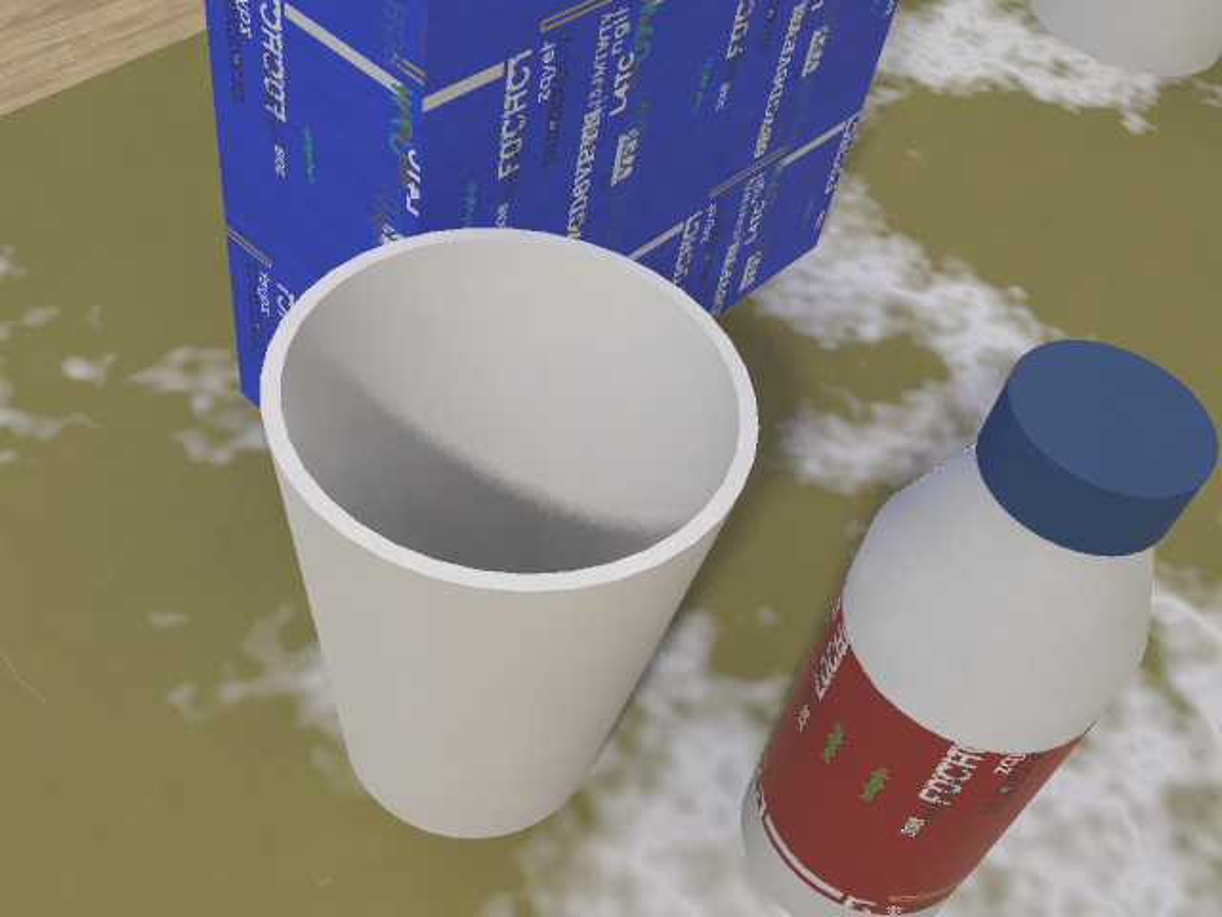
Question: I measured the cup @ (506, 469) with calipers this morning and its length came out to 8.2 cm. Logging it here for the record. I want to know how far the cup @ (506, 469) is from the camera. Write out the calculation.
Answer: True size = 8.2 cm (given)
Edge pixels: (463, 229), (597, 755)
Apparent size = sqrt((597 - 463)^2 + (755 - 229)^2) = 543 px
Focal length: about 1320 px
Distance from the camera = focal length * true size / apparent size = 1320 * 8.2 / 543 = 19.9 cm
